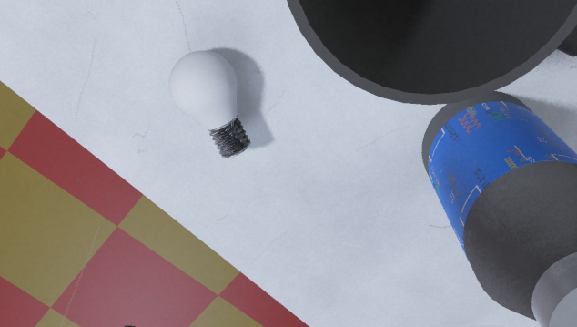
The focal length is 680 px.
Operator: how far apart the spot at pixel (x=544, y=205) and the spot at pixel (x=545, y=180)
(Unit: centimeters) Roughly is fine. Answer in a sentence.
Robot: In the real scene, the spot at pixel (x=544, y=205) and the spot at pixel (x=545, y=180) are separated by 1 centimeter, point to point.
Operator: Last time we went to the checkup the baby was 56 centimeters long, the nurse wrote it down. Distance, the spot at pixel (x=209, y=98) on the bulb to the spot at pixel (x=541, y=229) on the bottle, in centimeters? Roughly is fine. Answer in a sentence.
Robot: A string stretched from the spot at pixel (x=209, y=98) on the bulb to the spot at pixel (x=541, y=229) on the bottle would measure 13 centimeters.
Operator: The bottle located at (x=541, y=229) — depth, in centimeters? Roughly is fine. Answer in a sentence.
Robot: Measured from the camera, the bottle located at (x=541, y=229) is 20 centimeters away.
